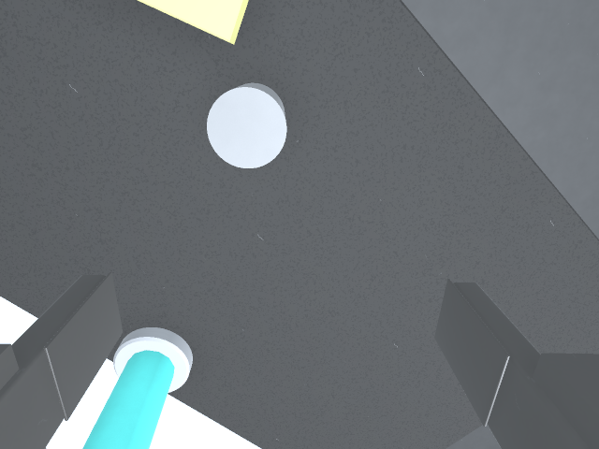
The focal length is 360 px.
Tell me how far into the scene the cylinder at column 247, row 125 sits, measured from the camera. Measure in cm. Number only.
26.2
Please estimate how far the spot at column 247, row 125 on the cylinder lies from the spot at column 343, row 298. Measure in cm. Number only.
24.5
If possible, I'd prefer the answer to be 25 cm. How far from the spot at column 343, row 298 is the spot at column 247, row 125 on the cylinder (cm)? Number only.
24.5
